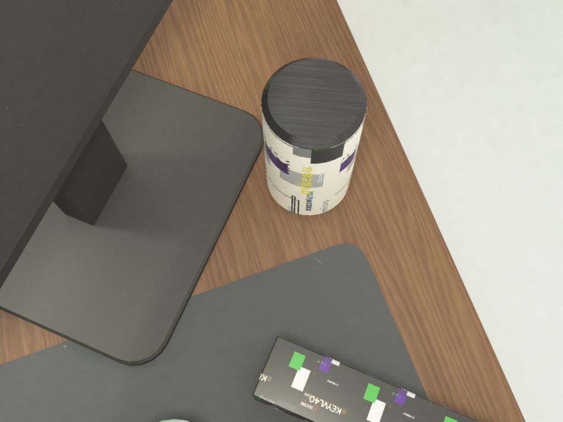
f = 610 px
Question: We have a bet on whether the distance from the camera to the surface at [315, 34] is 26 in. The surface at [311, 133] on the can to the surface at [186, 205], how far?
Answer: 5.7 in.

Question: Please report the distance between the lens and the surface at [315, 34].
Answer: 21.4 in.

